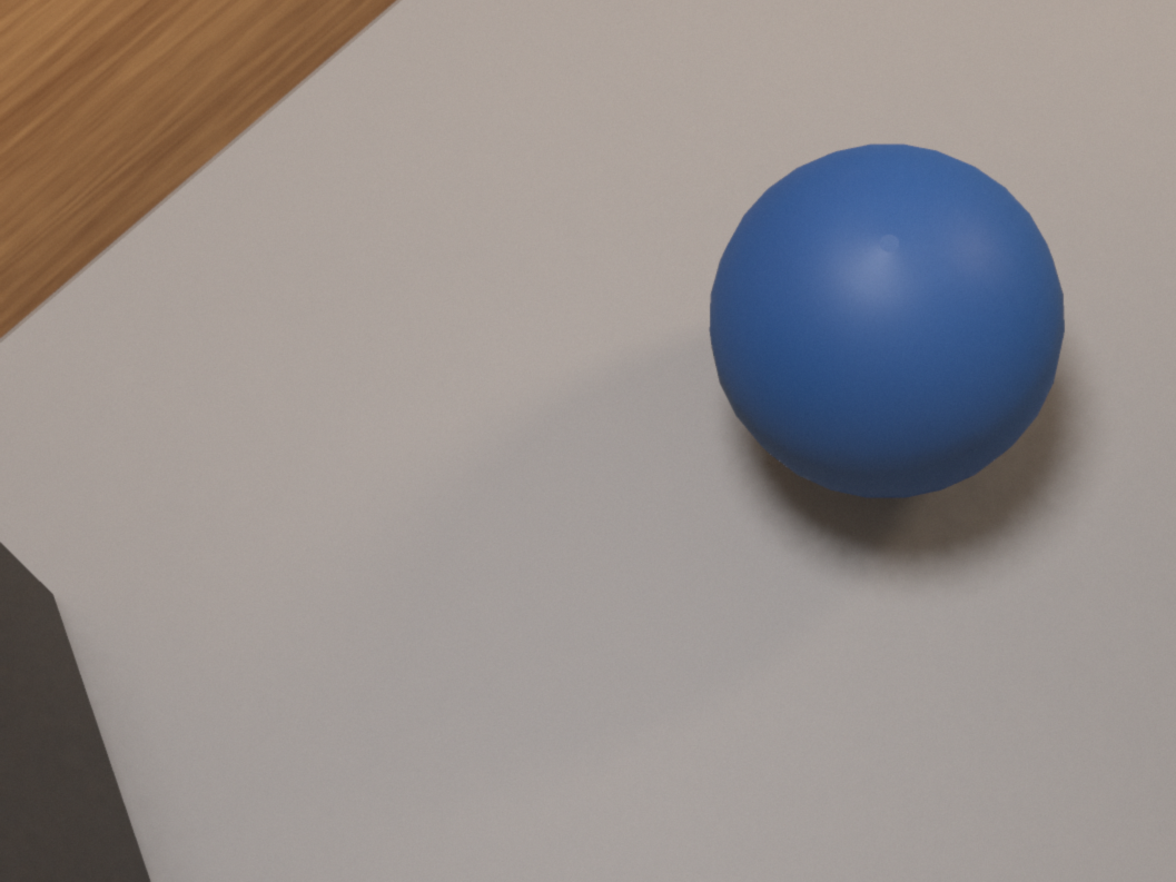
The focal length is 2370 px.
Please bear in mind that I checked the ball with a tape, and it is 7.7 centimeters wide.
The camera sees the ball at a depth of 49.3 centimeters.
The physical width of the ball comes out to 7.7 centimeters.
